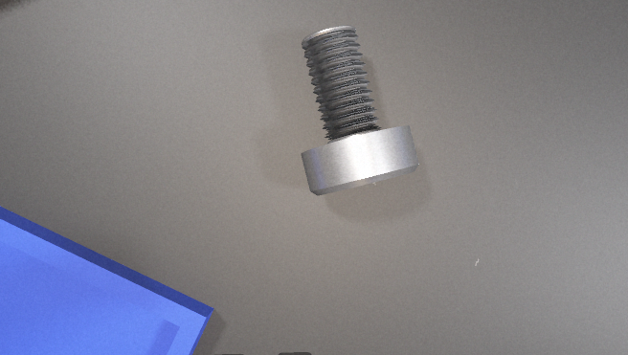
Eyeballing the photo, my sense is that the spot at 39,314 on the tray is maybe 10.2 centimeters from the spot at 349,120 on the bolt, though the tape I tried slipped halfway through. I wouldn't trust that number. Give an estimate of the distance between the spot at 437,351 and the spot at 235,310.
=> 6.2 centimeters
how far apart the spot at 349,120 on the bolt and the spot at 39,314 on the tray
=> 10.8 centimeters
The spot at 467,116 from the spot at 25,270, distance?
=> 13.9 centimeters
